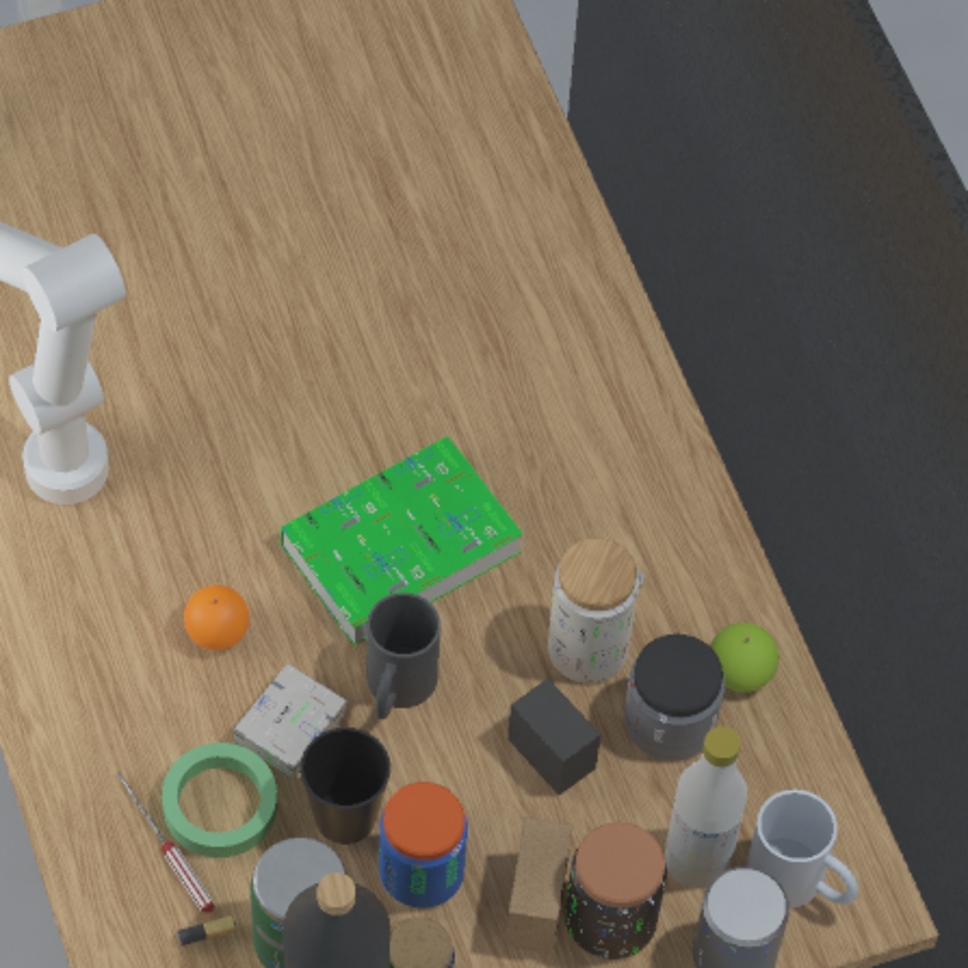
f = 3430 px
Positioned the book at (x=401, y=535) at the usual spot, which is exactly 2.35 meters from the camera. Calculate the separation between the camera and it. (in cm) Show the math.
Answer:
Distance from the camera ≈ 235.0 cm (as stated)
No estimate is needed, so the answer is 235.0 cm.
